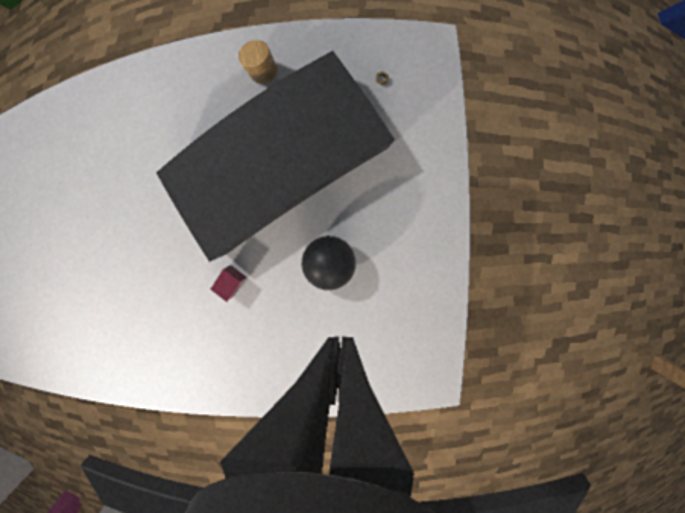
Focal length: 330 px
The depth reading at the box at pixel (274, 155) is 0.357 m.
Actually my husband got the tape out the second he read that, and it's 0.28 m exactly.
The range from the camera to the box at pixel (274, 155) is 0.28 m.
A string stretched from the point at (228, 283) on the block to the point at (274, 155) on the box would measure 0.132 m.
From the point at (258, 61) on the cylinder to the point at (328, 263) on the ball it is 0.2 m.
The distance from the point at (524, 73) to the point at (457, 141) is 0.764 m.
